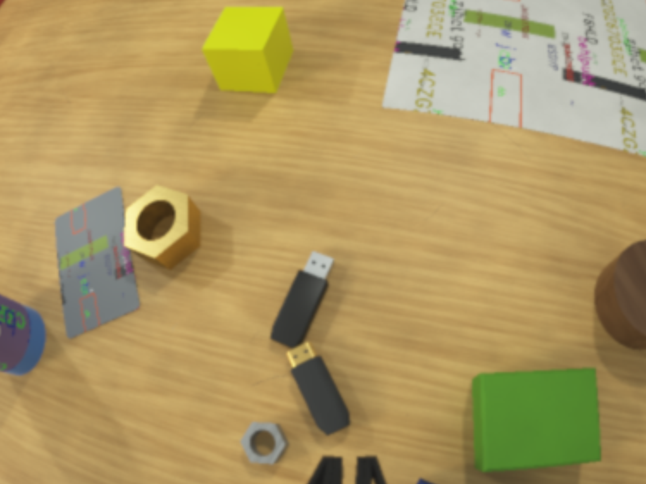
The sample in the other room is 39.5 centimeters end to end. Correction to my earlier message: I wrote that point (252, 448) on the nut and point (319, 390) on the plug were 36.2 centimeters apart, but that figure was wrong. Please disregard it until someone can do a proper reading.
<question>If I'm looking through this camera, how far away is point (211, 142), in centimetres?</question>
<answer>approximately 29.3 centimeters</answer>
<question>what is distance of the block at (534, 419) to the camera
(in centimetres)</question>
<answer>approximately 18.1 centimeters</answer>
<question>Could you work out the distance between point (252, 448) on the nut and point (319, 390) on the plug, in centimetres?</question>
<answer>approximately 4.4 centimeters</answer>
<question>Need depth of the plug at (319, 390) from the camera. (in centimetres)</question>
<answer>approximately 21.3 centimeters</answer>
